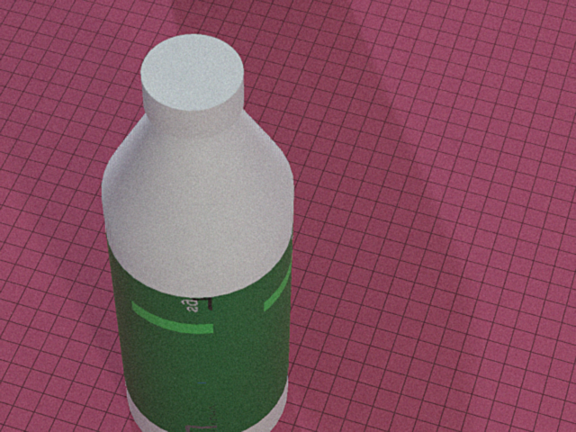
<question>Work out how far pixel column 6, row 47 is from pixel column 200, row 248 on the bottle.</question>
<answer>26.1 centimeters</answer>
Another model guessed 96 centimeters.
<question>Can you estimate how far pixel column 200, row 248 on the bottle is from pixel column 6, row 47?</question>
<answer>26.1 centimeters</answer>
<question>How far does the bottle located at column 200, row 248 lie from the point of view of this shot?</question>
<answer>48.4 centimeters</answer>
